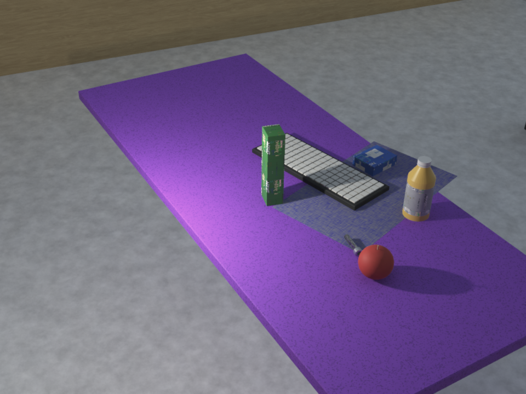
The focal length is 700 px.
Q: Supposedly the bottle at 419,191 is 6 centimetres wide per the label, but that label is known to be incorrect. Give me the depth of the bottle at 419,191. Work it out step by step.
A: Actual size ≈ 6.2 cm
Endpoints: (406, 186), (433, 191)
Apparent size = √((433 - 406)² + (191 - 186)²) = 27 px
Depth = focal length × actual size / apparent size = 700 × 6.2 / 27 = 160.7 cm
